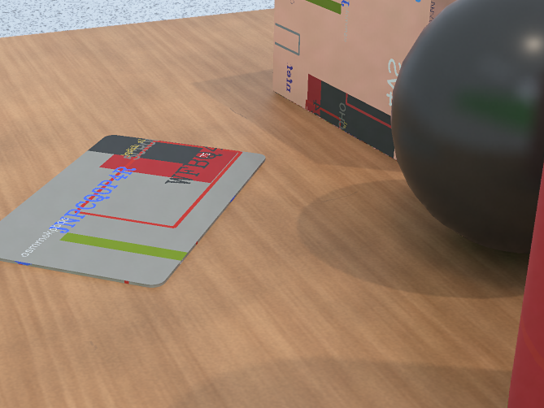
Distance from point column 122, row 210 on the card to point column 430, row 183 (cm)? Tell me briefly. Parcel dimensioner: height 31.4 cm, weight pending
Straight line: 8.6 cm.
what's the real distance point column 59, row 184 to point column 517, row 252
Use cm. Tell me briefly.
About 12.8 cm, straight-line.
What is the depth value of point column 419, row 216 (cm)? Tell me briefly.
It's 28 cm away.
